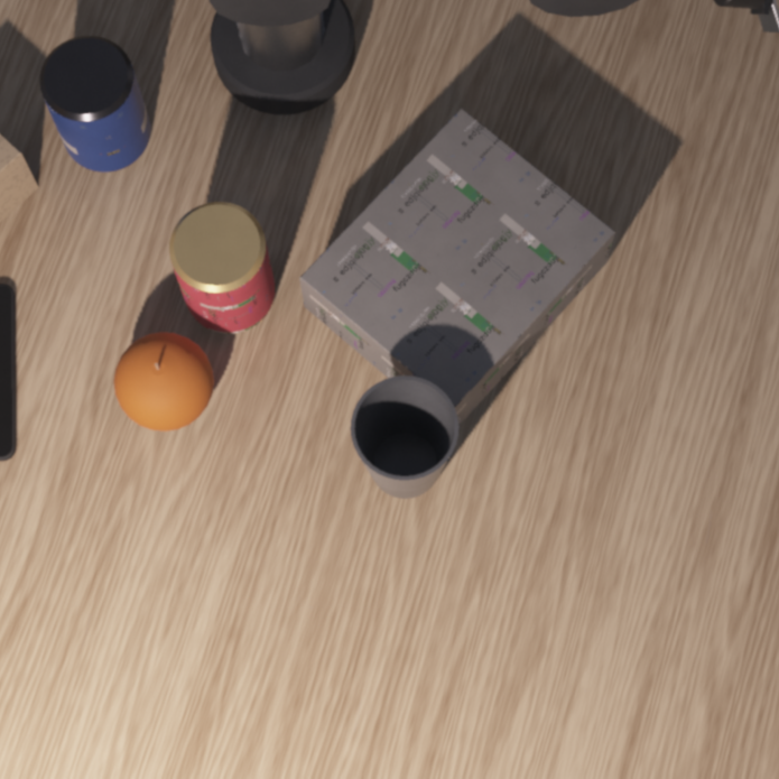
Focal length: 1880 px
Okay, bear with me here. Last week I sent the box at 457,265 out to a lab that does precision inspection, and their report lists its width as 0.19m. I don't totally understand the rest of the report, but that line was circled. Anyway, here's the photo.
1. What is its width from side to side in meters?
0.19m wide.
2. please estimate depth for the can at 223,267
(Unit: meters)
1.34m from the camera.
